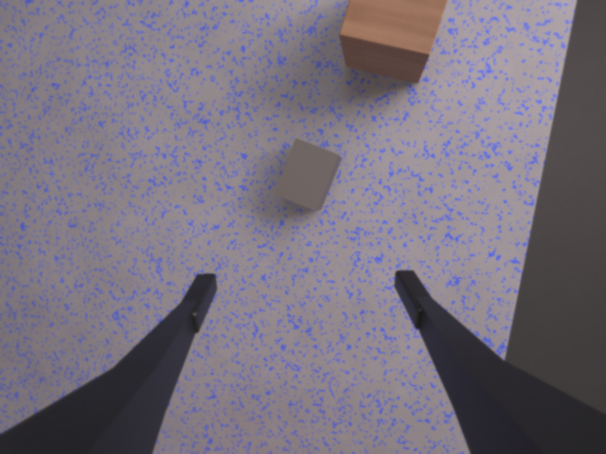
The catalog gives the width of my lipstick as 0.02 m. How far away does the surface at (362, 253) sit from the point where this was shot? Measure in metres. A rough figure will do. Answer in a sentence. I'd estimate 0.29 m.
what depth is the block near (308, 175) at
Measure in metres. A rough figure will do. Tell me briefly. Approximately 0.27 m.
